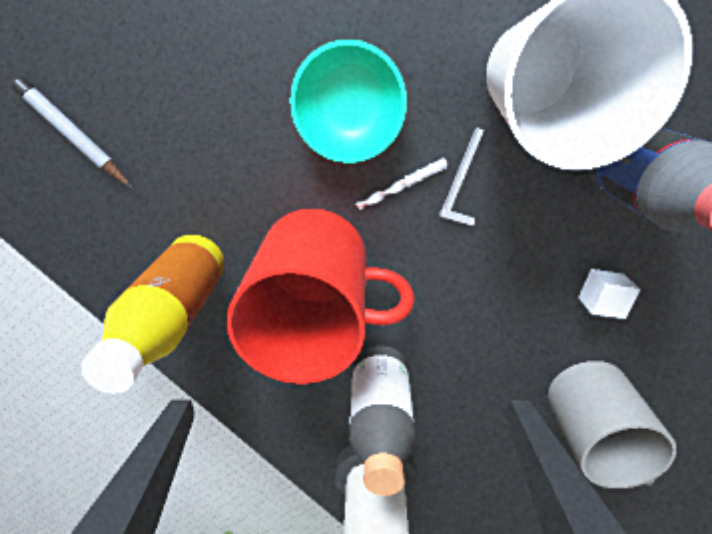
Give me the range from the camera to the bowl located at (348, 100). 32.8 centimetres
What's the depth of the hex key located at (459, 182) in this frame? 35.1 centimetres
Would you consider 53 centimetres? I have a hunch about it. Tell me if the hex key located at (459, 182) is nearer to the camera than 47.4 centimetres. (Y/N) Y
